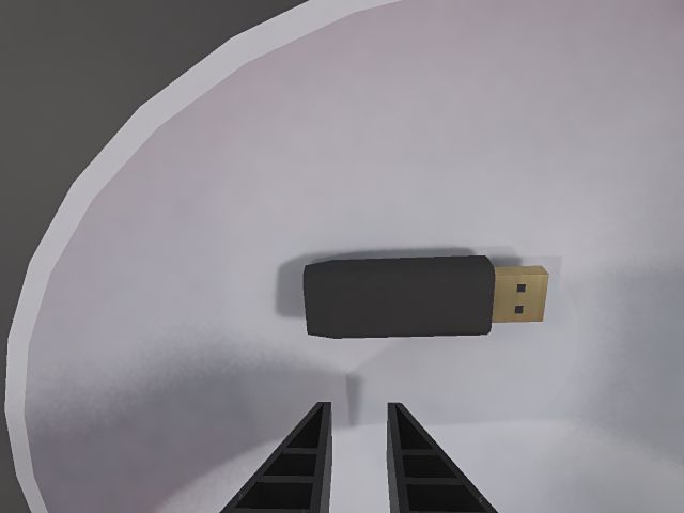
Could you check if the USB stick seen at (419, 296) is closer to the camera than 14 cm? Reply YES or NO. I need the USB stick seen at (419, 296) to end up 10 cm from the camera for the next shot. YES
